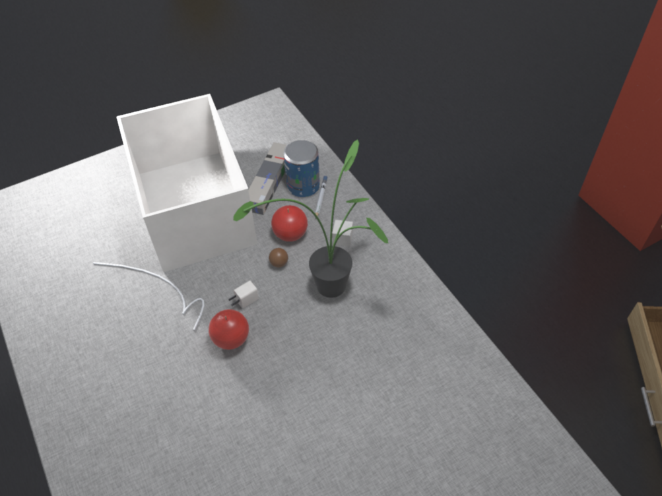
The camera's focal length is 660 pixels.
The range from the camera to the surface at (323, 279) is 1.22 meters.
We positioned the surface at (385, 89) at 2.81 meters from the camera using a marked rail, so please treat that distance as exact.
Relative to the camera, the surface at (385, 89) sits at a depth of 2.81 meters.
